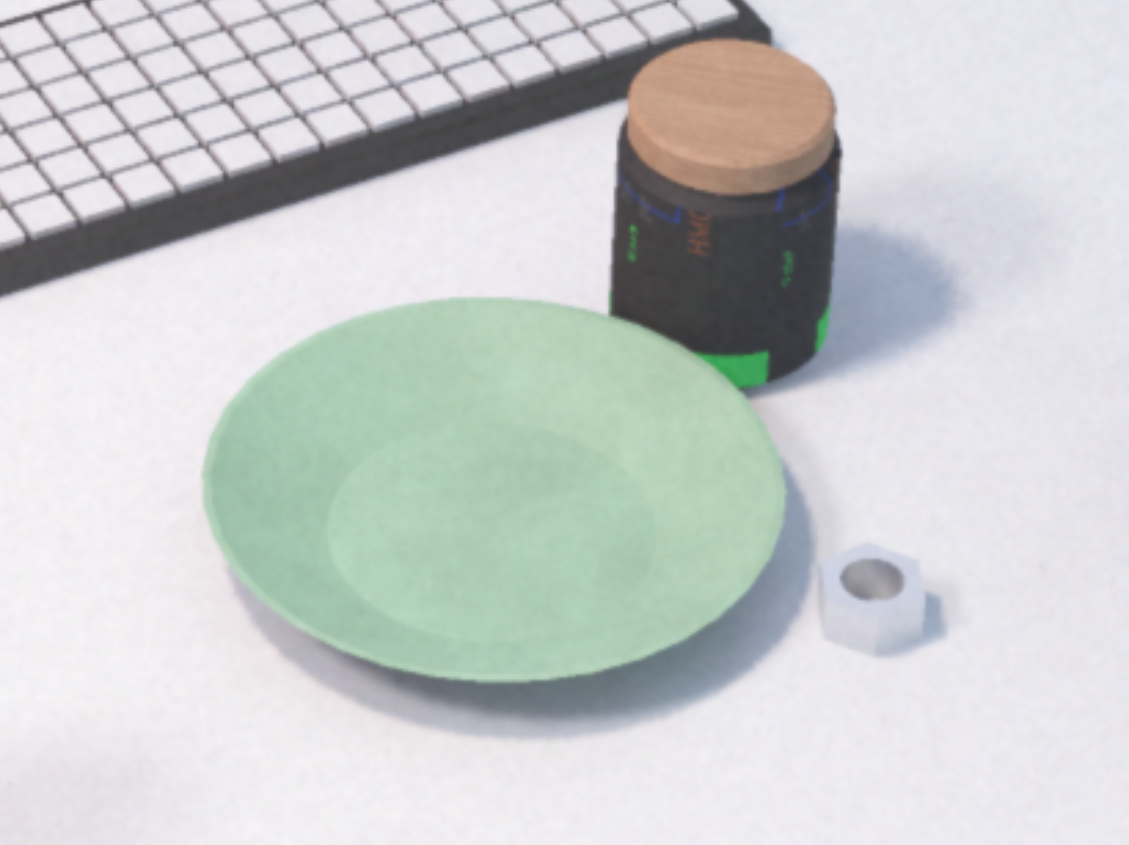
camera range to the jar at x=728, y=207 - 2m
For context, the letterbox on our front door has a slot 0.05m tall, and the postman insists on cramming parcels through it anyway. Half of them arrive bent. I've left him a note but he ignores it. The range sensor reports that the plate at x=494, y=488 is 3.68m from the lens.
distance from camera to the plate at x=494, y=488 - 3.68m
